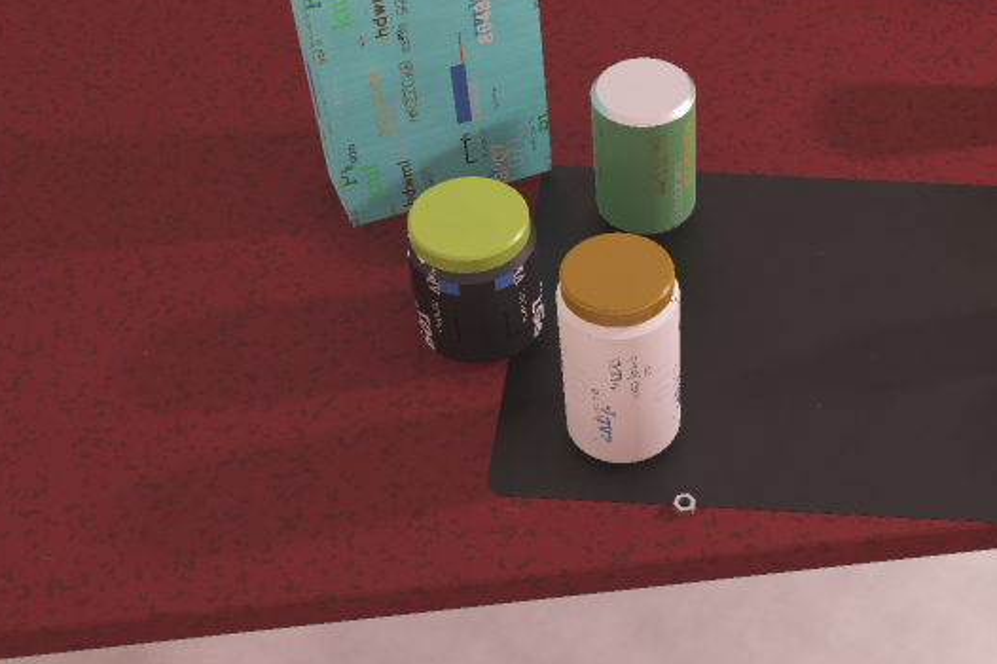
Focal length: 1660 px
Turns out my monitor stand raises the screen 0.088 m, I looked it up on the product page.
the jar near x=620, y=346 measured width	0.072 m
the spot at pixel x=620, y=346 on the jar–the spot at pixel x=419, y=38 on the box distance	0.294 m
